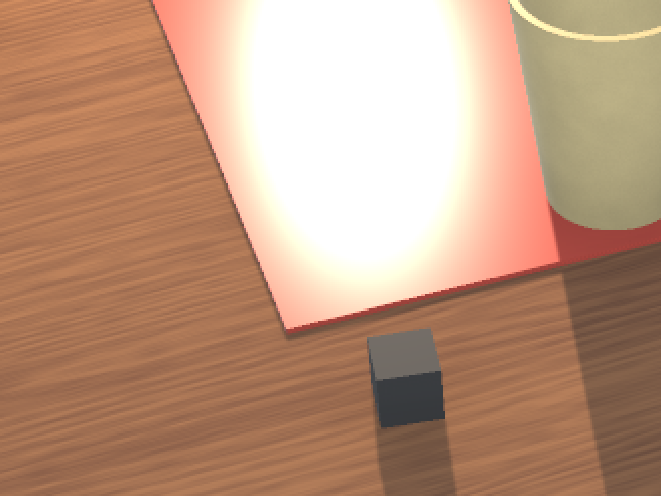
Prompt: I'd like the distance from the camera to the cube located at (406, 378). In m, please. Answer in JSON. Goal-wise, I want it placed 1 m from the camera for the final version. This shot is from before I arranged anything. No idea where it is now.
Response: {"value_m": 0.934}

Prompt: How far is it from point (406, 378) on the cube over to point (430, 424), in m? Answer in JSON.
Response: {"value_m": 0.023}

